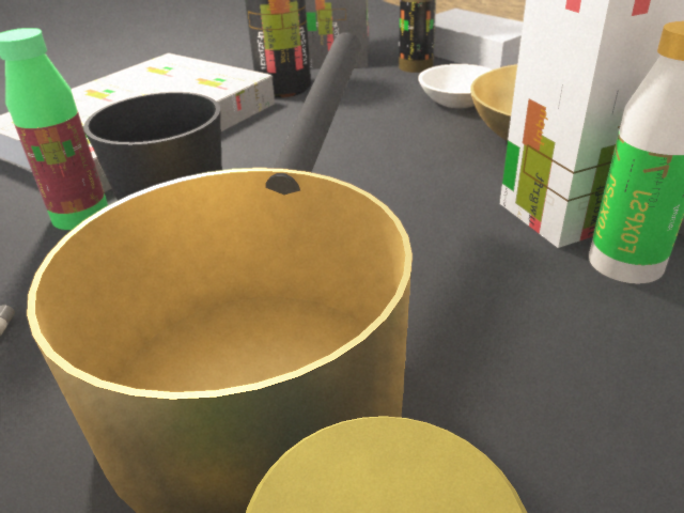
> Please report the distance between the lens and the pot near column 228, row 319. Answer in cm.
37.6cm.
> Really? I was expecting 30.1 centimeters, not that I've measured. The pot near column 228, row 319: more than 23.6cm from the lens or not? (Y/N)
Y.
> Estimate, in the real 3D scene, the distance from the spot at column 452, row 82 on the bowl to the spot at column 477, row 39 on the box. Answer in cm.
8.9cm.
